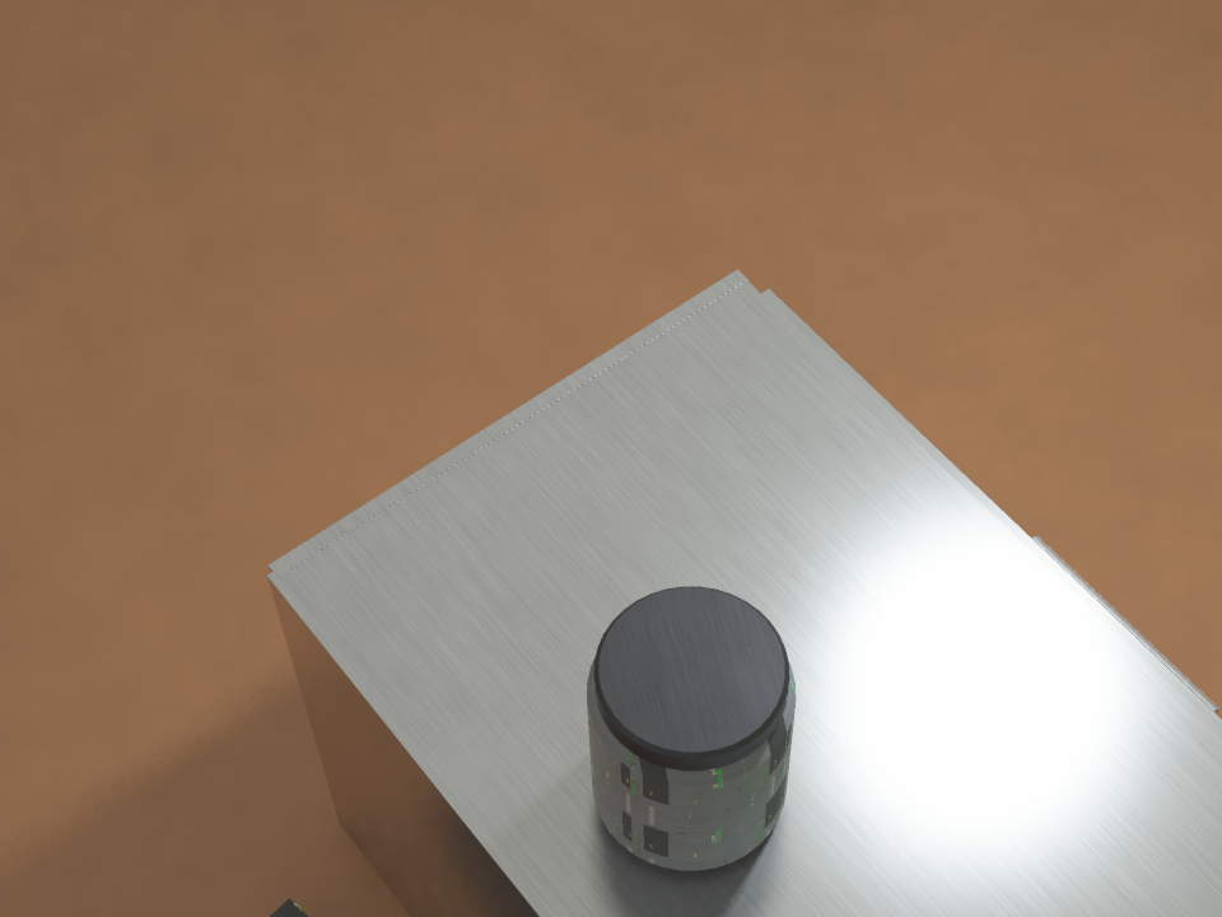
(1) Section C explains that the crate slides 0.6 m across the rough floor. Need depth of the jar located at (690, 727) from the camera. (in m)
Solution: 0.88 m.
